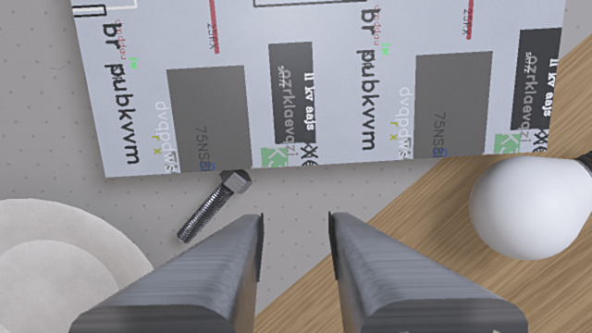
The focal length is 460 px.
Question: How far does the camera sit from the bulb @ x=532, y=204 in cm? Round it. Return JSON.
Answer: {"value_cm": 23}

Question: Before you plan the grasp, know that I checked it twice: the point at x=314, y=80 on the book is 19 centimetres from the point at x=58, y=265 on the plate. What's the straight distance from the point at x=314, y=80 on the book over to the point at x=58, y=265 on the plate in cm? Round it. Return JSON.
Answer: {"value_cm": 19}

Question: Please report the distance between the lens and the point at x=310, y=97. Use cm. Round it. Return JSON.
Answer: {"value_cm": 23}

